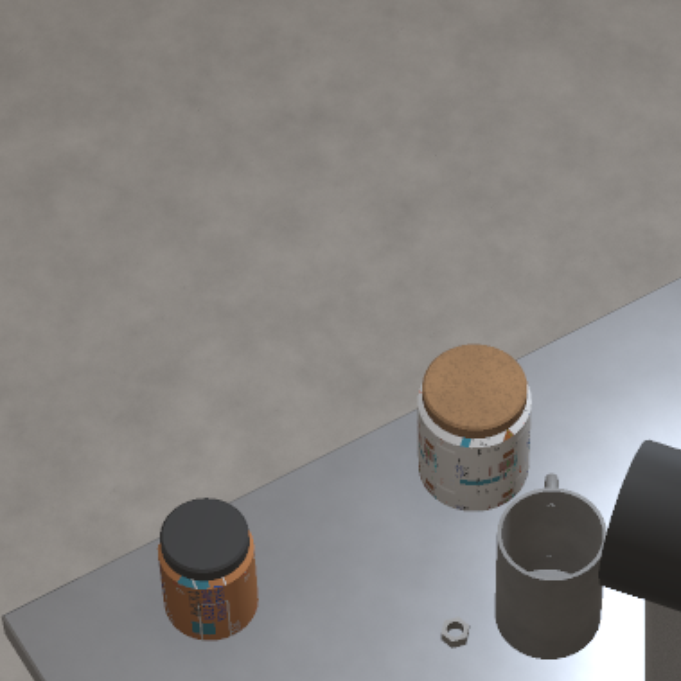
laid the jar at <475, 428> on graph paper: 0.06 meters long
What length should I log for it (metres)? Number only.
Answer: 0.06
